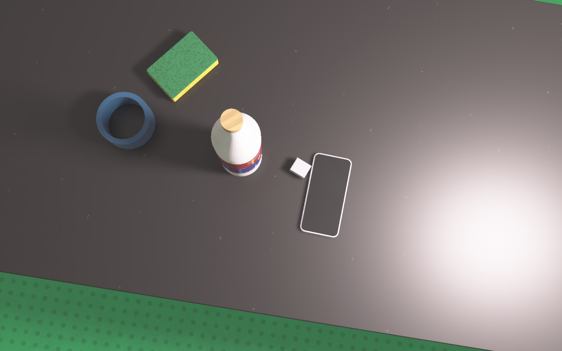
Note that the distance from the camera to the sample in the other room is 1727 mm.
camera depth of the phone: 1068 mm.
